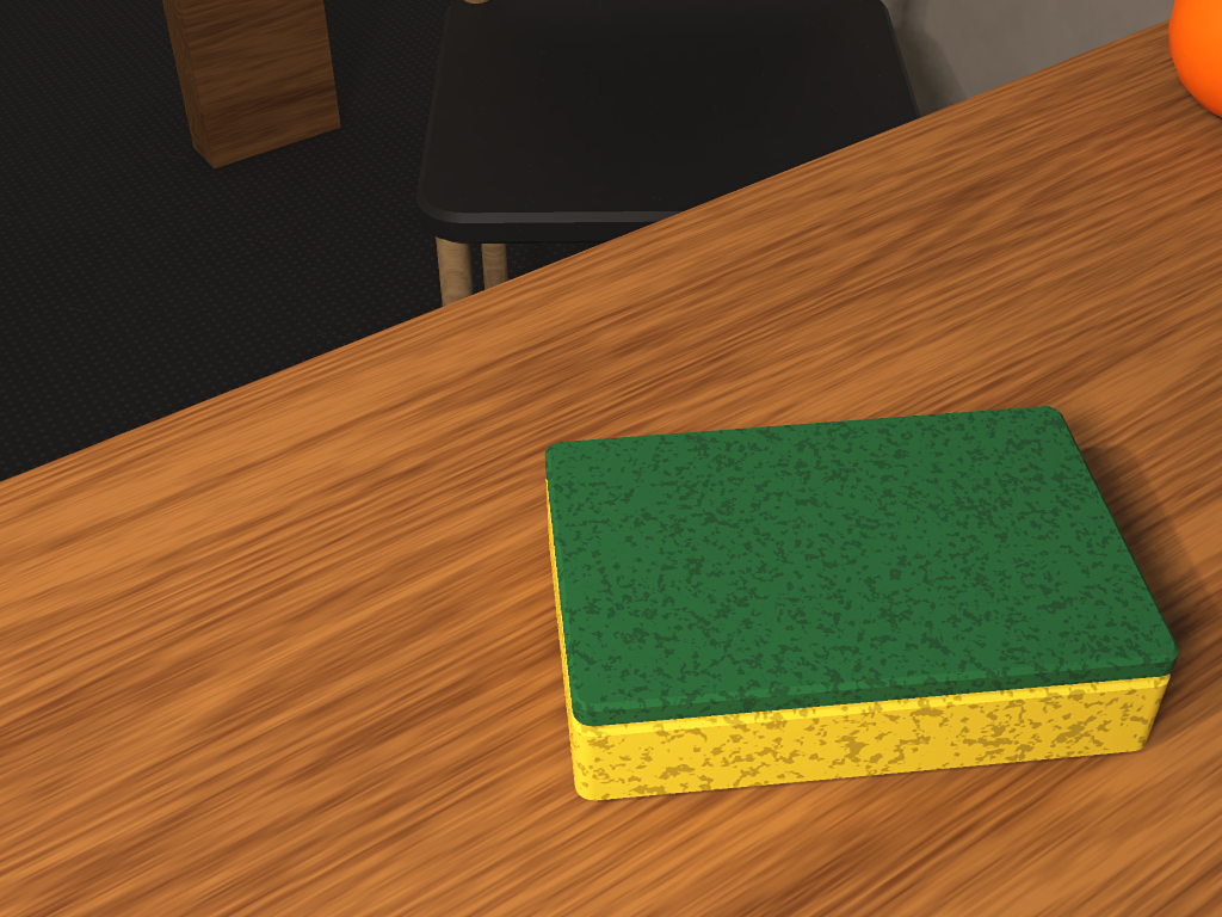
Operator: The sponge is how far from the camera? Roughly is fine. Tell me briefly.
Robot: The distance from the camera to the sponge is 29 cm.
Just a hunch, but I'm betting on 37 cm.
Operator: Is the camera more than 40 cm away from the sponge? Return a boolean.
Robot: false
